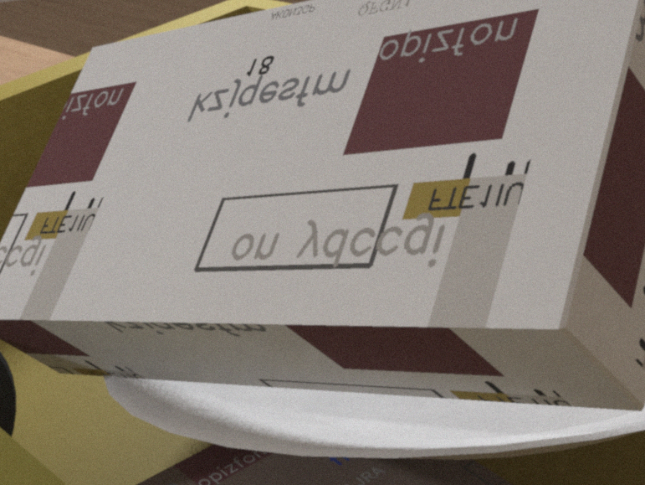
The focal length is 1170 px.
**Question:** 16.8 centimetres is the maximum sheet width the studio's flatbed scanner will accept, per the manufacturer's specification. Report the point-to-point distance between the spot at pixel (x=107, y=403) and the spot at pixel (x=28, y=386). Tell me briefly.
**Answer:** Around 3.2 centimetres.

